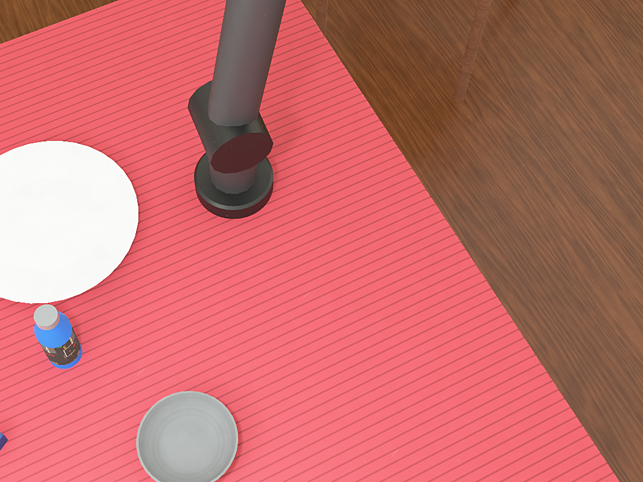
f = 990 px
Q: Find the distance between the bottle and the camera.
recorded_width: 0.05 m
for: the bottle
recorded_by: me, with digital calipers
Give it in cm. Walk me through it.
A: True span = 5.0 cm (as stated)
Opposite edges: (40, 344), (72, 328)
Apparent span = √((72 - 40)² + (344 - 328)²) = 36 px
Depth = focal length × true span / apparent span = 990 × 5.0 / 36 = 137.5 cm
